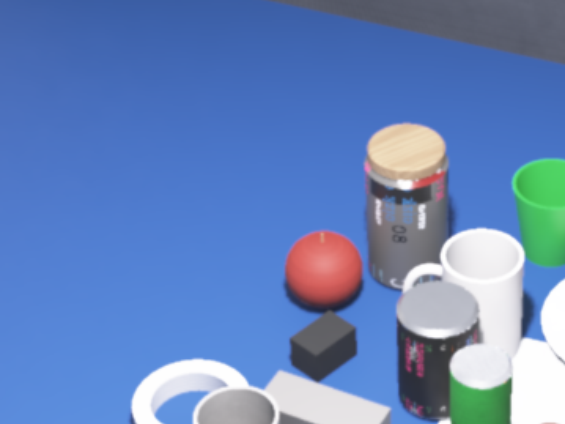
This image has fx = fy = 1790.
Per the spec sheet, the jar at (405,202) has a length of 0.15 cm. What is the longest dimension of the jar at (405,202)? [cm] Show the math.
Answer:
0.15 cm can't be right, so I'll go by the picture.
Distance from the camera ~ 173.1 cm
Opposite edges: (406, 125), (406, 276)
Size in pixels = 276 - 125 = 151 px
Physical size = distance from the camera * size in pixels / focal length = 173.1 * 151 / 1790 = 14.6 cm
